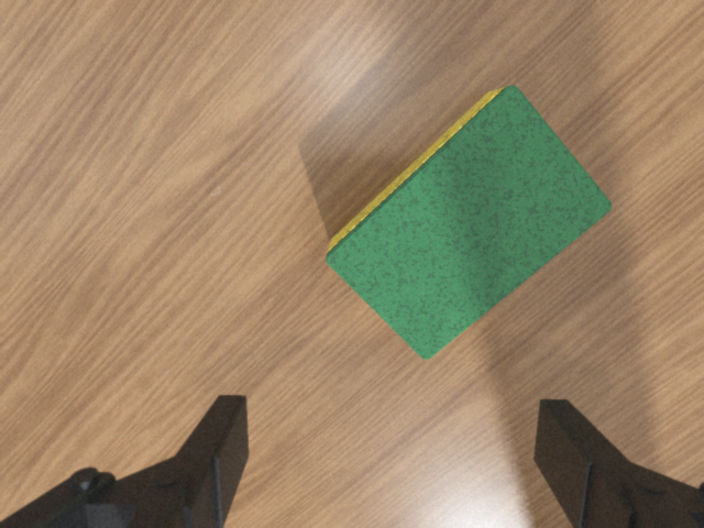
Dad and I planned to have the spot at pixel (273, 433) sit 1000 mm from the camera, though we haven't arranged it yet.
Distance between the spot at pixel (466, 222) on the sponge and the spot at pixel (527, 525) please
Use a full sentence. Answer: The vector from the spot at pixel (466, 222) on the sponge to the spot at pixel (527, 525) has a length of 186 mm.
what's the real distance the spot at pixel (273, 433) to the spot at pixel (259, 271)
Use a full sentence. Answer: Going straight from the spot at pixel (273, 433) to the spot at pixel (259, 271) covers 90 mm.
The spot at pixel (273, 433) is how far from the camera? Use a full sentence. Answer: In camera coordinates, the spot at pixel (273, 433) has a depth of 249 mm.
